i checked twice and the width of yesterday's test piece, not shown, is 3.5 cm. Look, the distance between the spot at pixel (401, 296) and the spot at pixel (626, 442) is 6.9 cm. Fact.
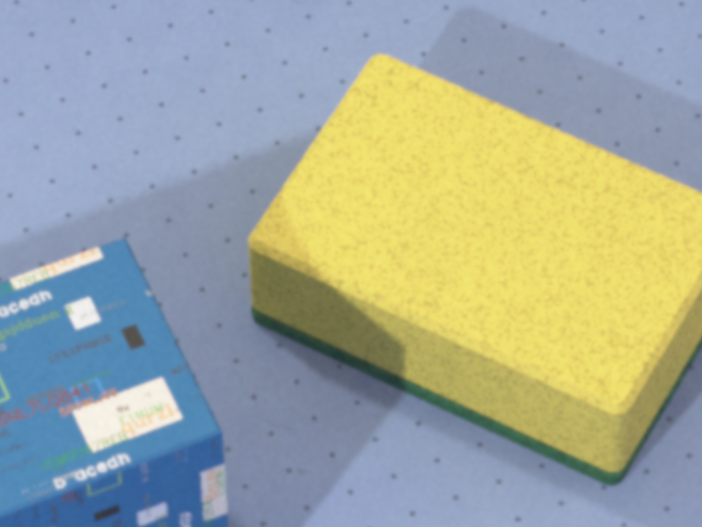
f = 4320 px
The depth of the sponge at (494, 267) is 112 cm.
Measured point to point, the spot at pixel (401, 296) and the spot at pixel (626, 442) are 6.9 cm apart.
